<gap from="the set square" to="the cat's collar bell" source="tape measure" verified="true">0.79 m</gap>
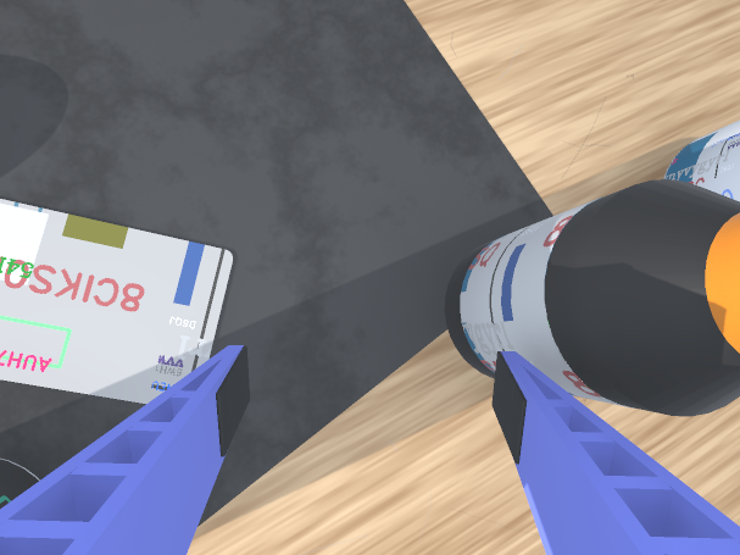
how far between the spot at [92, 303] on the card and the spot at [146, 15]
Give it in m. 0.1 m
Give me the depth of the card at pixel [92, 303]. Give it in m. 0.16 m
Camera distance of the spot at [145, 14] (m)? 0.17 m
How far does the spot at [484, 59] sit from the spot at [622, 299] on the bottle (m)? 0.13 m
